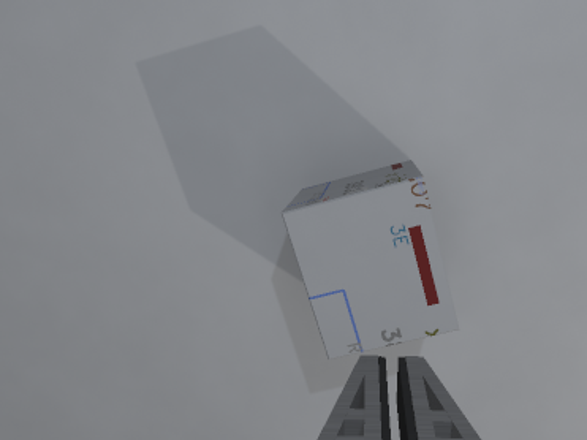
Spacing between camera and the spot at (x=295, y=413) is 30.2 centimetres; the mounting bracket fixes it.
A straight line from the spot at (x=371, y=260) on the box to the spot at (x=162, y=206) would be 14.1 centimetres long.
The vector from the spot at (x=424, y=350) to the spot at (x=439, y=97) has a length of 15.7 centimetres.
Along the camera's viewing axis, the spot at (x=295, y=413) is 30.2 centimetres out.
